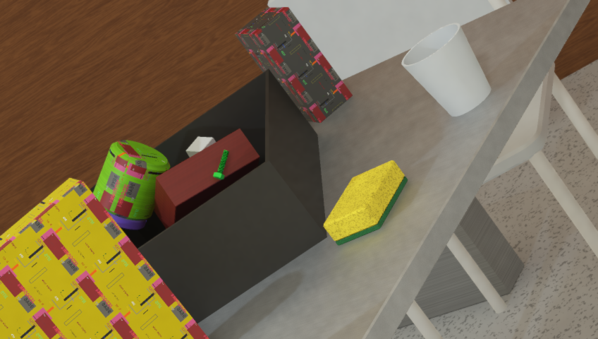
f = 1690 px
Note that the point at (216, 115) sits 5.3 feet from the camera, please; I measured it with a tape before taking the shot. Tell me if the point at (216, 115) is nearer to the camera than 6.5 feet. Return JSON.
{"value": true}

